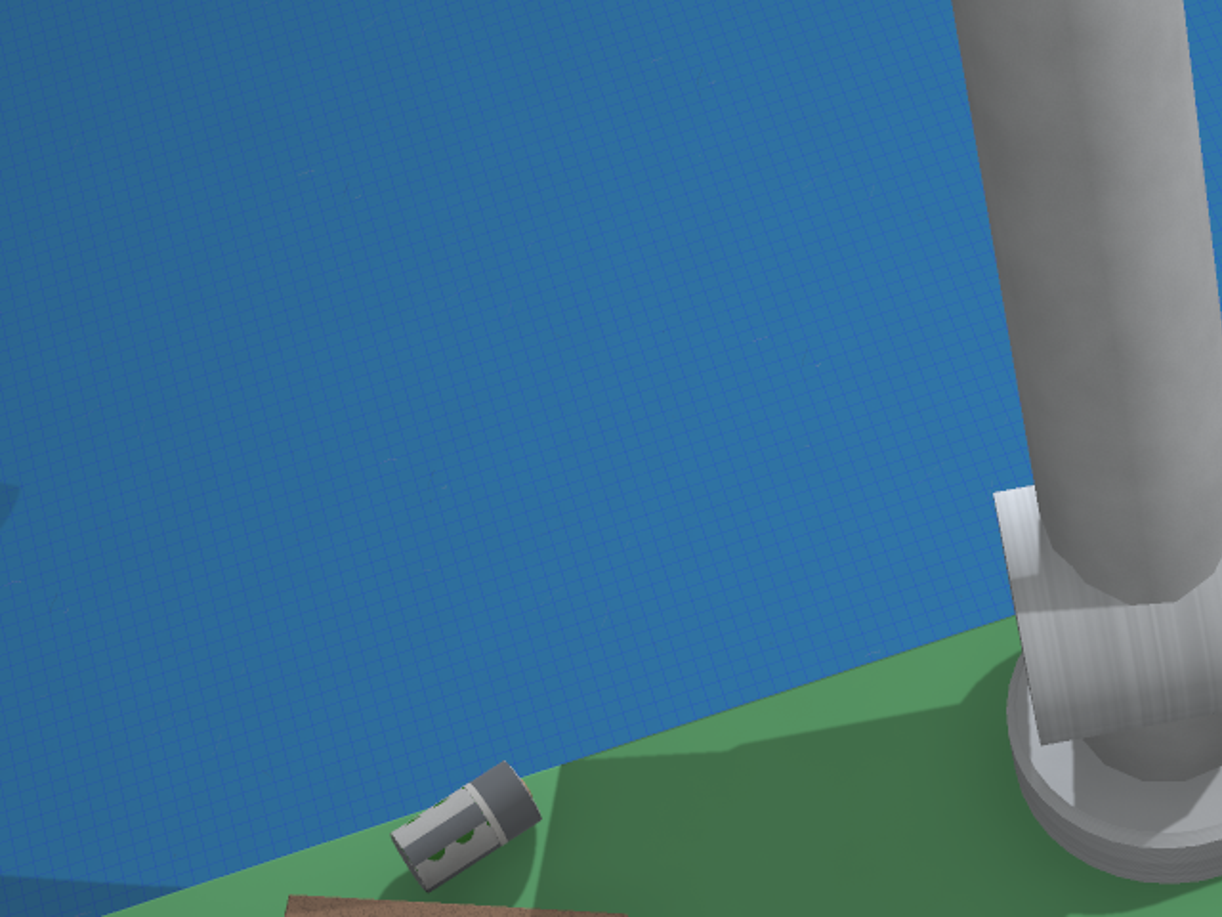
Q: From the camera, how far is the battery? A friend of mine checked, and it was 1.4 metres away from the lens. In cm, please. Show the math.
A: Distance = 140.0 cm (your figure)
No estimate is needed, so the answer is 140.0 cm.
